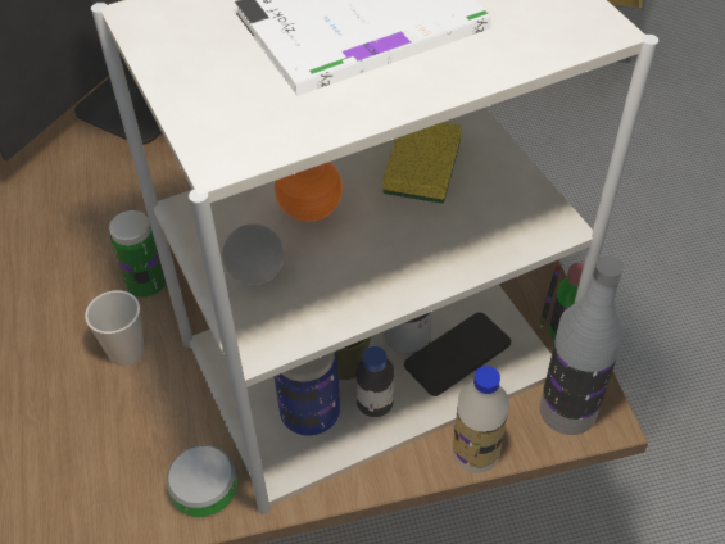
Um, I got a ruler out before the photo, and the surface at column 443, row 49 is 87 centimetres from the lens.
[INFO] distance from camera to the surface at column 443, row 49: 87 centimetres.
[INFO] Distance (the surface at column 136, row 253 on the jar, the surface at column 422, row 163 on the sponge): 44.3 centimetres.
